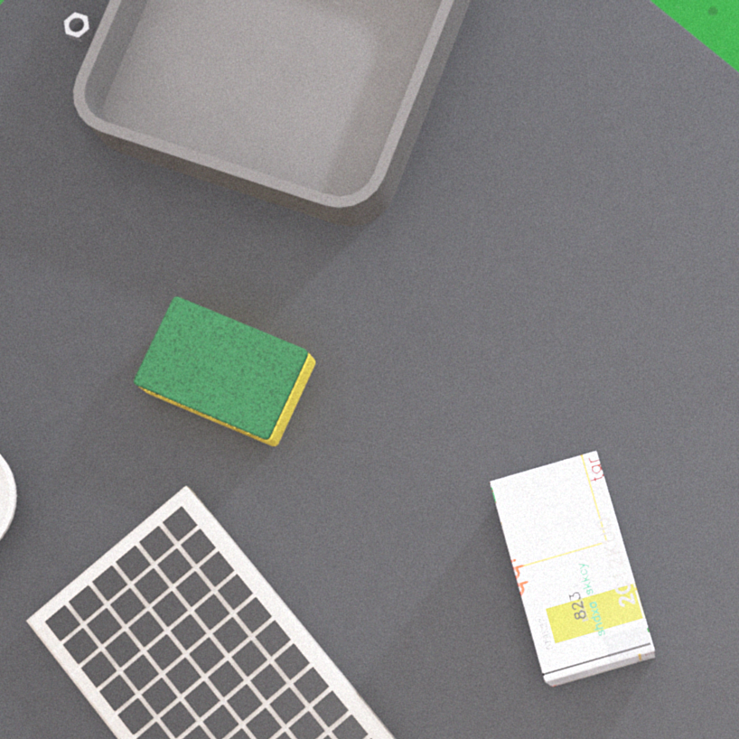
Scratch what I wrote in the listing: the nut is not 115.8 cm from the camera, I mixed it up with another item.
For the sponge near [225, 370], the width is 6.4 cm.
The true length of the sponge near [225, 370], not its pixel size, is 10 cm.
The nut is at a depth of 117.3 cm.
